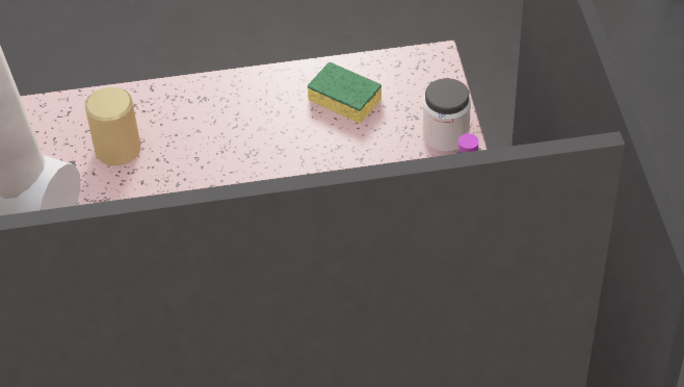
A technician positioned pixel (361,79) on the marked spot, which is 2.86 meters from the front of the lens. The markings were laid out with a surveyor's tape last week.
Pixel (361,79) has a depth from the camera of 2.86 meters.
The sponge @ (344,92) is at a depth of 2.84 meters.
